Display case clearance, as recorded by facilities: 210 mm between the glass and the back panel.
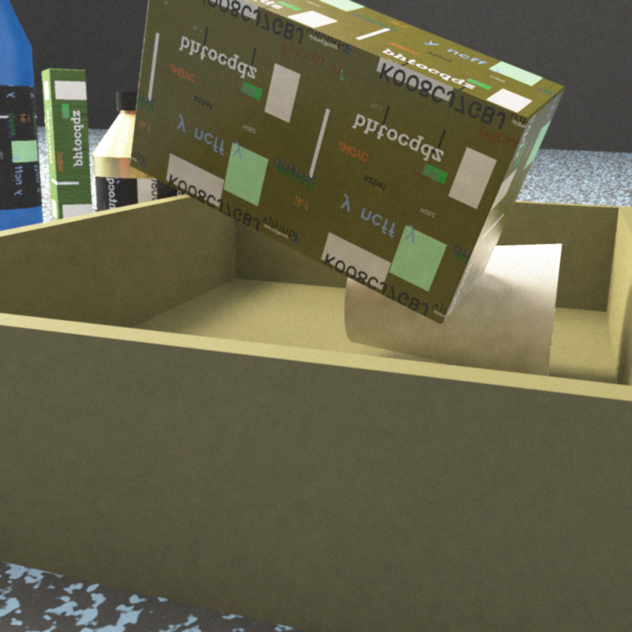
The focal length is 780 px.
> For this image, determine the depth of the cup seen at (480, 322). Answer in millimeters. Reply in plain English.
The cup seen at (480, 322) has a depth from the camera of 367 mm.
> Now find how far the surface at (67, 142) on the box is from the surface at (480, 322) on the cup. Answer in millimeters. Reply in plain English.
Taking depth into account, the surface at (480, 322) on the cup and the surface at (67, 142) on the box are 651 mm apart.
